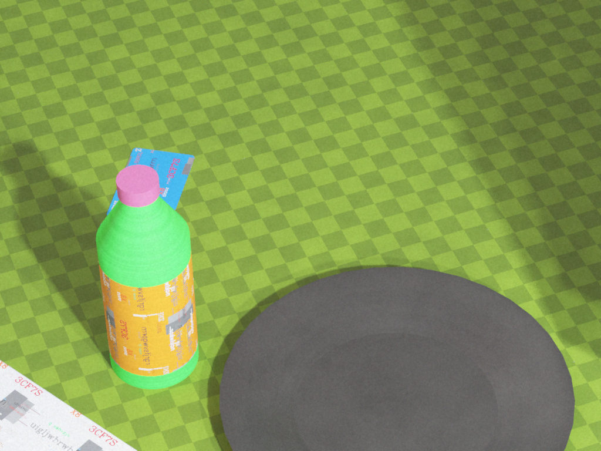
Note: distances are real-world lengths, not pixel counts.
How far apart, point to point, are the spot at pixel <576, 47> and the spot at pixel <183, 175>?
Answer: approx 1.3ft
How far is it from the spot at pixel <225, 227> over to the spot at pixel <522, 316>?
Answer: Just about 0.9ft.
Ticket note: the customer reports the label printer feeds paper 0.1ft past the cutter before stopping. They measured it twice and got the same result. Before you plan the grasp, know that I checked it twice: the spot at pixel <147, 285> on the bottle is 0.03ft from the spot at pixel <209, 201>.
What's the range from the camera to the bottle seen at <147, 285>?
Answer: The camera is 4.7ft from the bottle seen at <147, 285>.
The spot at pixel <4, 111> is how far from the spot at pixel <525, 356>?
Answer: They're about 1.7ft apart.
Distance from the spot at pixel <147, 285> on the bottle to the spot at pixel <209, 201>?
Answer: About 0.8ft, going by the photo. Is 0.03ft a typo?
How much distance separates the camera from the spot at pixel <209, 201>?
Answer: Roughly 5.5ft from the viewpoint.
